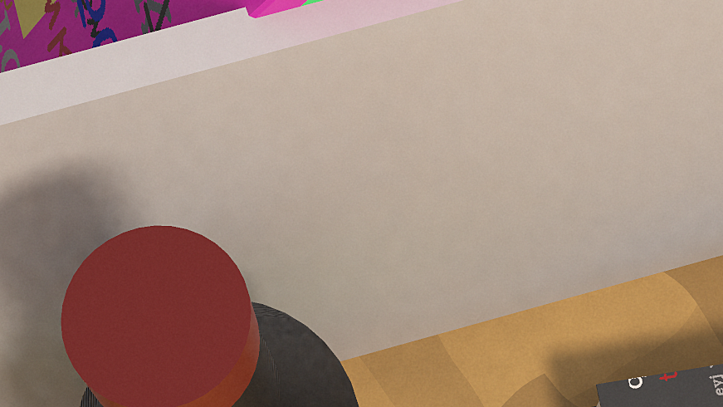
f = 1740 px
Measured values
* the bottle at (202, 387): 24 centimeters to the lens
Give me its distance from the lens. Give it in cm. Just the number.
24
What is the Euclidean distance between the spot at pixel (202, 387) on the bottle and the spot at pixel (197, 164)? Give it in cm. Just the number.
7
